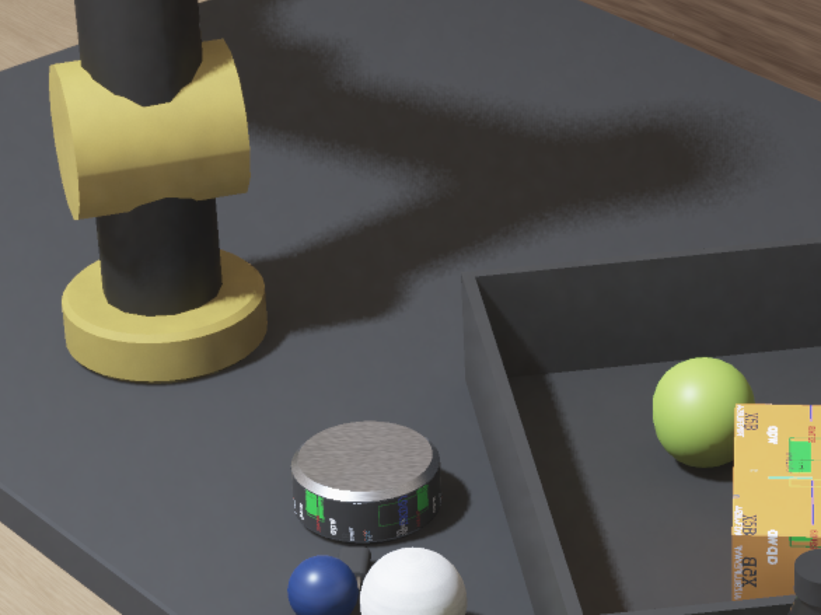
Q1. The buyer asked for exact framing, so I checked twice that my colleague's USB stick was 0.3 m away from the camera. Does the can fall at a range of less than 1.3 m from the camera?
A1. no

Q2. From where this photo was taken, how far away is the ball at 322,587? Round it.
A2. The depth at the ball at 322,587 is 1.7 m.

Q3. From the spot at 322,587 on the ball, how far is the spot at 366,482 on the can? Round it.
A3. The vector from the spot at 322,587 on the ball to the spot at 366,482 on the can has a length of 0.1 m.

